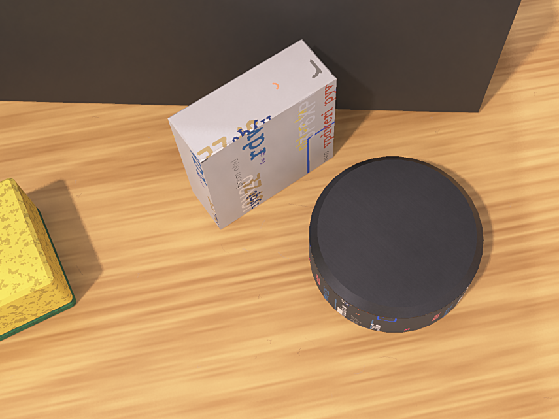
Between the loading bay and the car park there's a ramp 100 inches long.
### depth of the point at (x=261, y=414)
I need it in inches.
approximately 14.2 inches

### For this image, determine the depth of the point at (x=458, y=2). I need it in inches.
approximately 13.2 inches

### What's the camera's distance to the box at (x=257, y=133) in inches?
approximately 13.4 inches

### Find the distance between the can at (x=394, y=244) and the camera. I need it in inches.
approximately 14 inches

